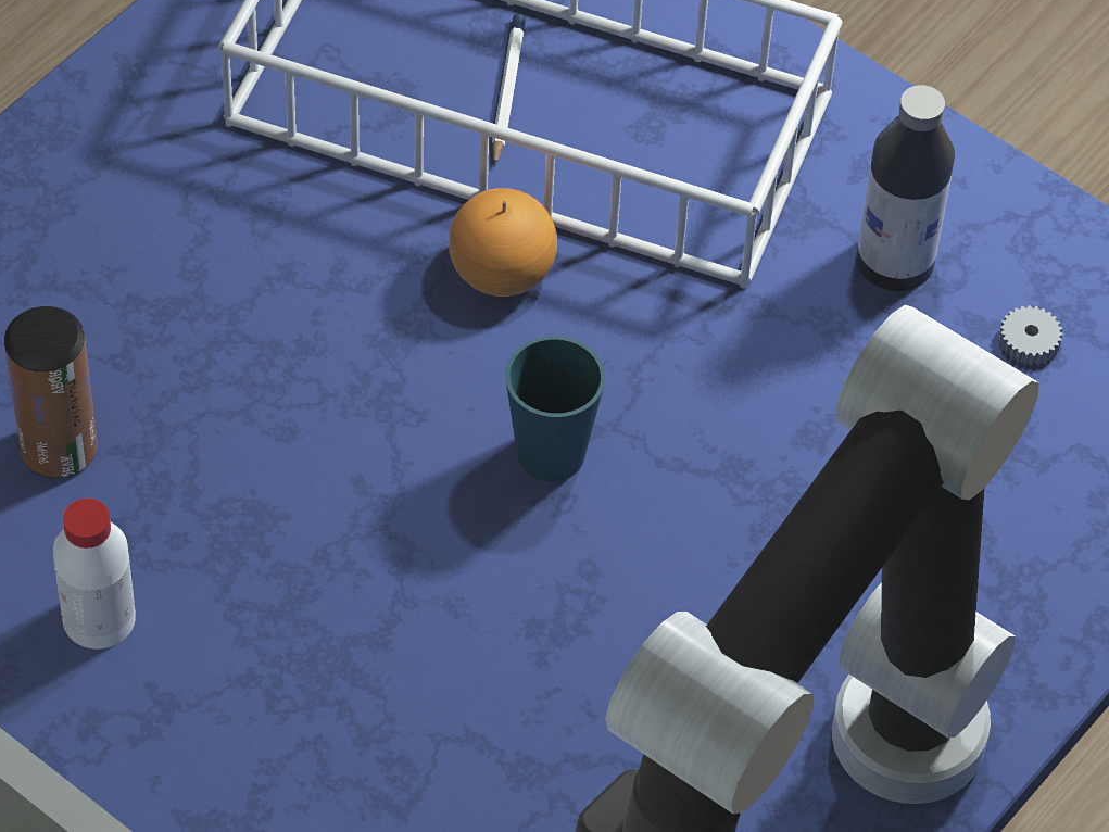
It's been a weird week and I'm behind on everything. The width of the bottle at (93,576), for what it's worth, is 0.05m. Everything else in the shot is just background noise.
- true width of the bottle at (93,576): 0.05m
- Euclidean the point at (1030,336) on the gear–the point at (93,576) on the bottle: 0.73m
